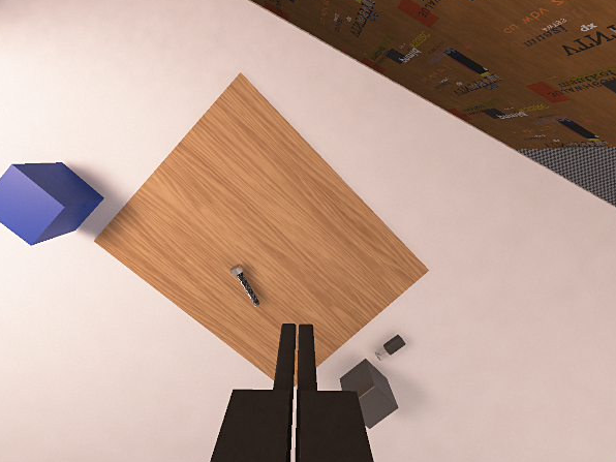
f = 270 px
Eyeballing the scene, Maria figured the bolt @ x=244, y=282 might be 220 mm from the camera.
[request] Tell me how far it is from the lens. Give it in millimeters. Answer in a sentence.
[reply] The bolt @ x=244, y=282 sits 323 mm from the camera.
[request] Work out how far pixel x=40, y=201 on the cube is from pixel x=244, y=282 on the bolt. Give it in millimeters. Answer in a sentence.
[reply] From pixel x=40, y=201 on the cube to pixel x=244, y=282 on the bolt it is 203 mm.
